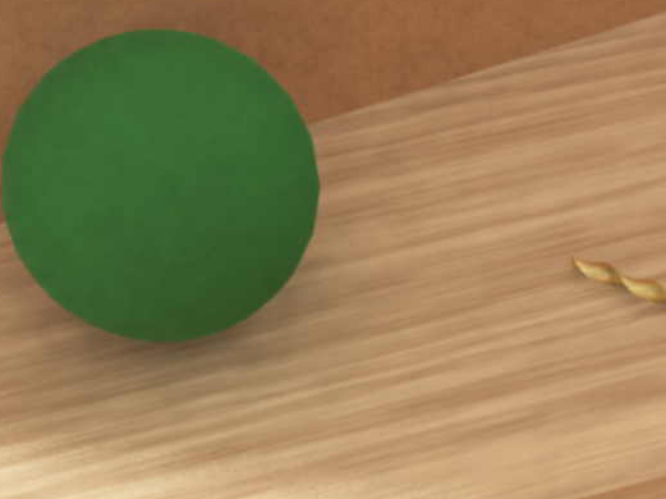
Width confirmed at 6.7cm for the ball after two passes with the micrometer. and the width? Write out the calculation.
True size: about 6.7 cm, as given
No estimate is needed, so the answer is 6.7 cm.
